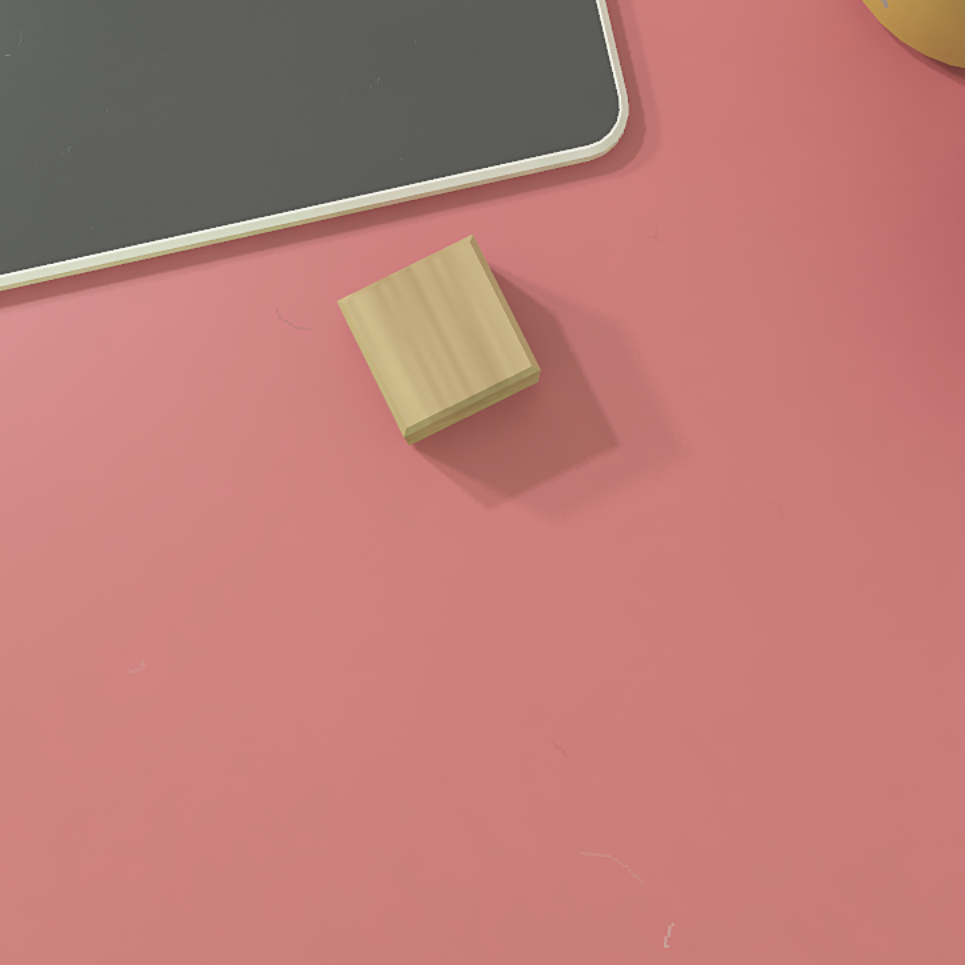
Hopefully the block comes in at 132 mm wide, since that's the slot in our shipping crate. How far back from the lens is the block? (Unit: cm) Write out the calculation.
Actual span ≈ 2.9 cm
Edges: (372, 374), (508, 306)
Span in pixels = √((508 - 372)² + (374 - 306)²) = 152 px
Focal length ≈ 2090 px
Depth = focal length × actual span / span in pixels = 2090 × 2.9 / 152 = 39.9 cm
